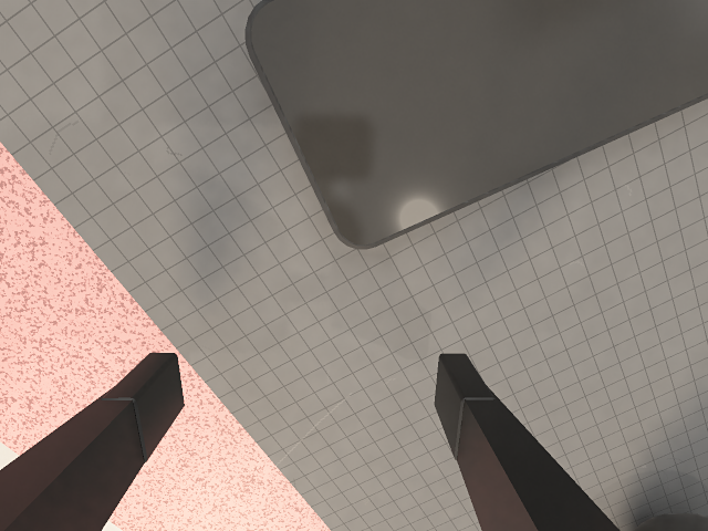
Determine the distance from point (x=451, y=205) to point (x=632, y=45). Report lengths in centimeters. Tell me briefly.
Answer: Approximately 6.2 cm.
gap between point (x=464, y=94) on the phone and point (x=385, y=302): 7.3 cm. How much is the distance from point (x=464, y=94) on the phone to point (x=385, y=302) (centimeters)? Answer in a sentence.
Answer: It comes to 7.3 cm.
